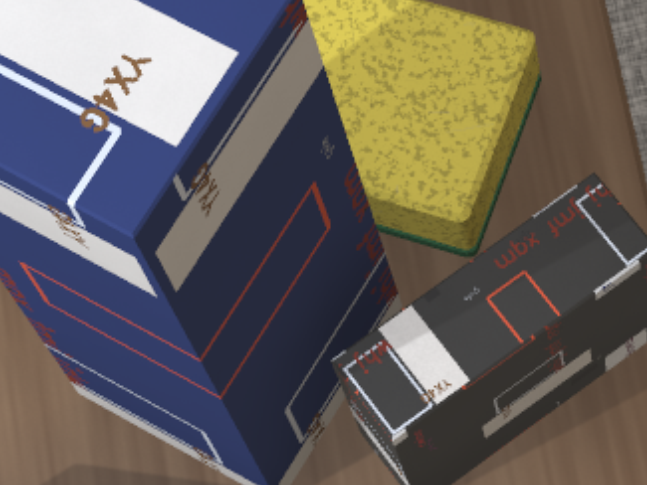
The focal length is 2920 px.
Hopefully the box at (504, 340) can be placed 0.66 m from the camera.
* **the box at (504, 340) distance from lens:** 0.8 m
